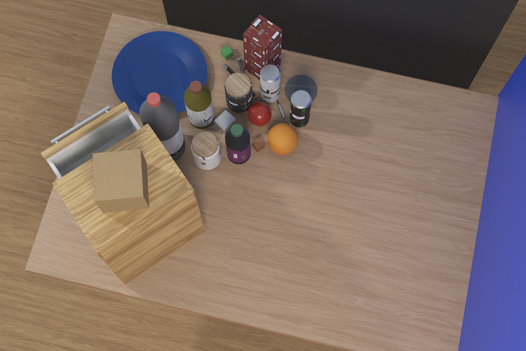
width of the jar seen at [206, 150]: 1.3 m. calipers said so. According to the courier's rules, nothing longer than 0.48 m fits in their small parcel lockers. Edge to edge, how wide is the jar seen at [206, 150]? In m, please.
1.3 m can't be right. It looks like about 0.07 m.
